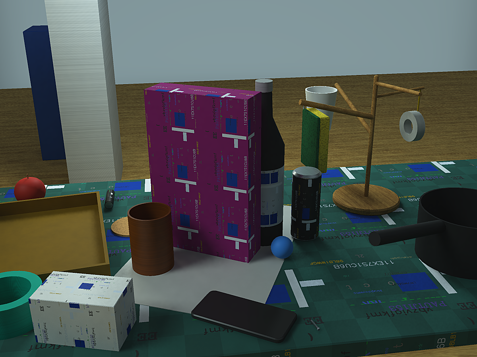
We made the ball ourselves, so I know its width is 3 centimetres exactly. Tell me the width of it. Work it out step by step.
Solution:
Physical span ≈ 3.0 cm, as given
There's nothing to calculate: the width is 3.0 cm.
